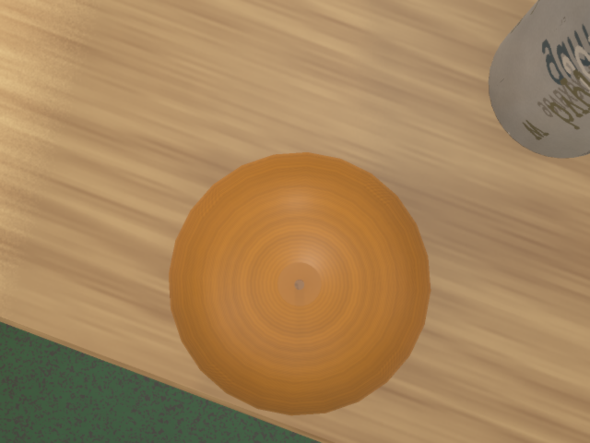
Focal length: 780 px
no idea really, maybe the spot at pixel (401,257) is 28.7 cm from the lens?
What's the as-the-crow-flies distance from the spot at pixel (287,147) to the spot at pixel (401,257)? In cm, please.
8.3
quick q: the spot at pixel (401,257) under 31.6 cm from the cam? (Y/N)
Y
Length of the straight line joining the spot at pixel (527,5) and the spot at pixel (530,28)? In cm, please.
6.2
